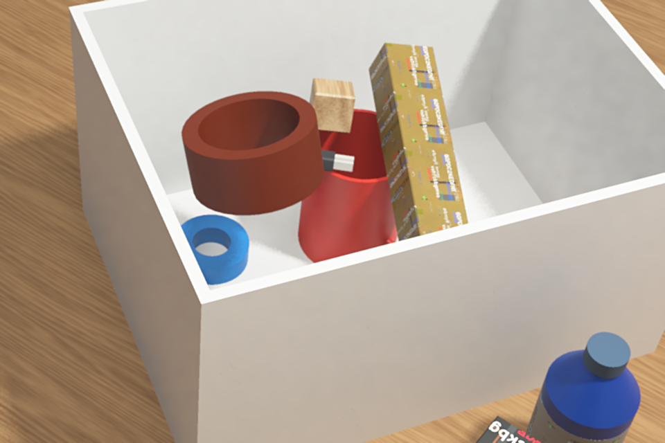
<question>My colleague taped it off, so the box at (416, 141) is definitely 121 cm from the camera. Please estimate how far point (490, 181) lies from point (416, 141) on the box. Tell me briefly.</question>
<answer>It comes to 25 cm.</answer>
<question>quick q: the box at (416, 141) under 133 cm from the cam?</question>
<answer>yes</answer>
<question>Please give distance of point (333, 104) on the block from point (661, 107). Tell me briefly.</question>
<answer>It comes to 30 cm.</answer>
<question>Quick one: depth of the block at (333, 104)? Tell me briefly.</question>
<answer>Depth: 124 cm.</answer>
